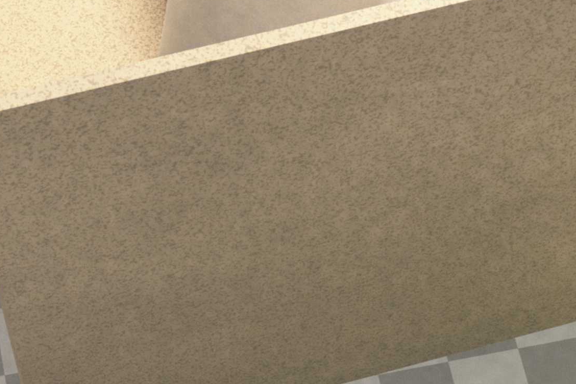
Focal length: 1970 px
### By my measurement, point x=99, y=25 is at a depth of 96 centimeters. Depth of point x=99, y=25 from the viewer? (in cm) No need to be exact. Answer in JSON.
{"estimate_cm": 96}

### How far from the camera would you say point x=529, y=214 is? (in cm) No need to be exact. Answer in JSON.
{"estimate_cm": 78}

